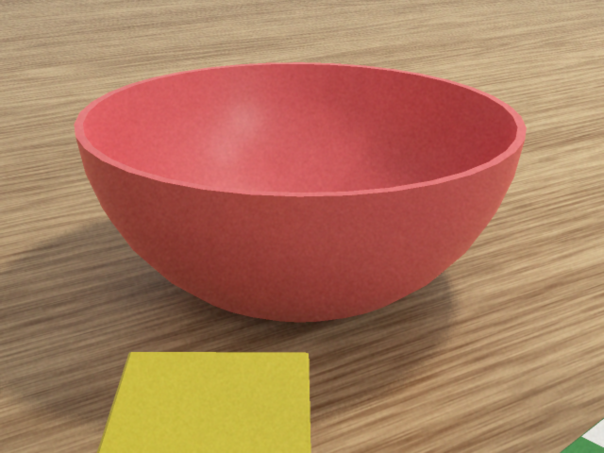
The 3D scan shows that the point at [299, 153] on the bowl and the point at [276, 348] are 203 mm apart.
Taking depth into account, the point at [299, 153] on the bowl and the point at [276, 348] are 203 mm apart.
